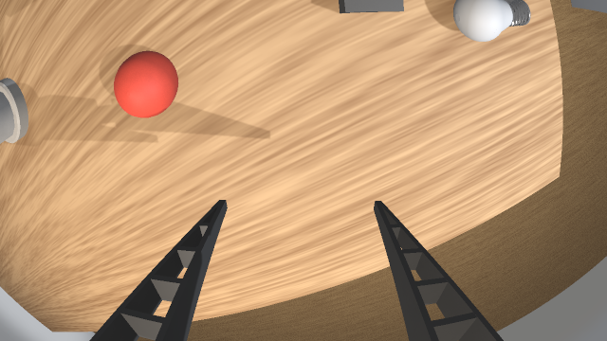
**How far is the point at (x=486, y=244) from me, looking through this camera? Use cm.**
170.5 cm.

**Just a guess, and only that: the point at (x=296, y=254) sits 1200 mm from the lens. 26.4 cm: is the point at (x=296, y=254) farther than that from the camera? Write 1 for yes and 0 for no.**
1

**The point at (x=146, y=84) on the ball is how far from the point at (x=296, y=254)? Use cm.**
26 cm.

